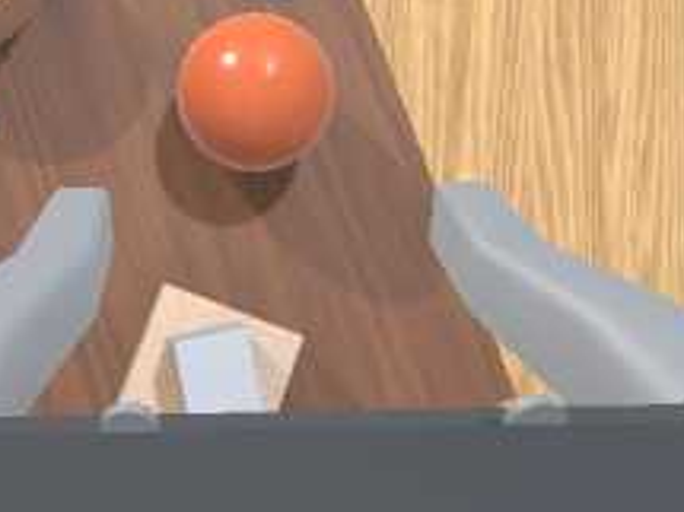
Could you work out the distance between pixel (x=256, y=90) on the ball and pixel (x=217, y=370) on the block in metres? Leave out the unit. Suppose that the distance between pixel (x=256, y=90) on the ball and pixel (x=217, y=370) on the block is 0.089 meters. 0.089
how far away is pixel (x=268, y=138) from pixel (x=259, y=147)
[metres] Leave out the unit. 0.005
